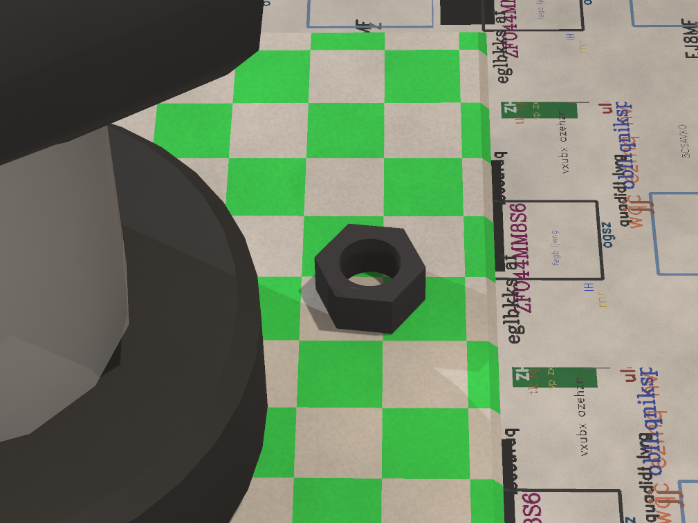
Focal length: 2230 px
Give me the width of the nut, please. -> 0.9 in
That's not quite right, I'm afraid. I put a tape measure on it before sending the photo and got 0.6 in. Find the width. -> 0.6 in
